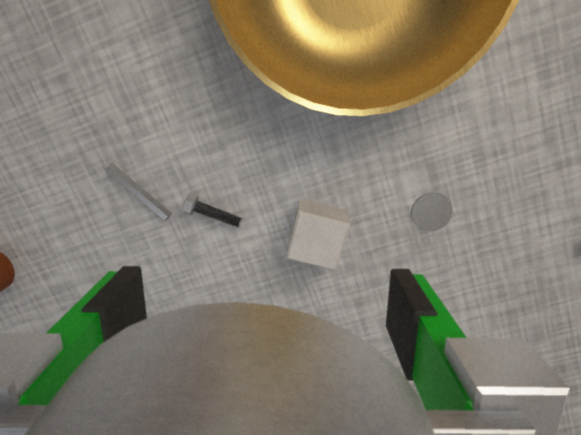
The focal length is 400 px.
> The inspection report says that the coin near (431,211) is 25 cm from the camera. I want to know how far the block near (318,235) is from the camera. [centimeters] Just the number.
22.9
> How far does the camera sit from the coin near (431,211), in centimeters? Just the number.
25
